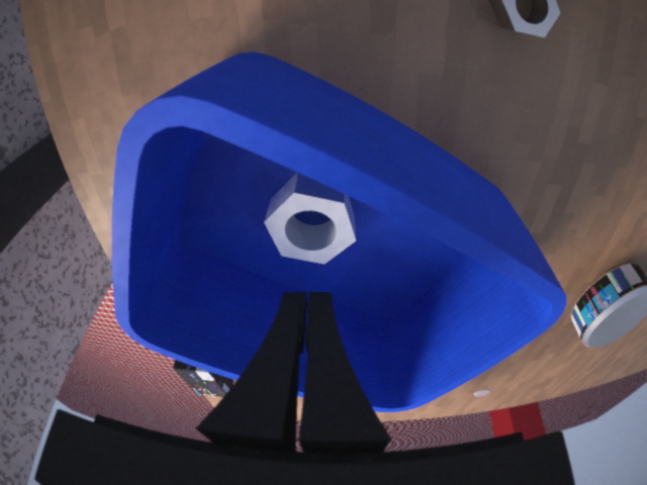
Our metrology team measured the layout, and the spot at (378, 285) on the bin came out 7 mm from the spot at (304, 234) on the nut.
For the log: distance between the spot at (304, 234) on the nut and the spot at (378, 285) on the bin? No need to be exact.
It looks closer to 7 centimeters, so I'd double-check that 7 mm.
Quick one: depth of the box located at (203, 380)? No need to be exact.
Approximately 28 centimeters.
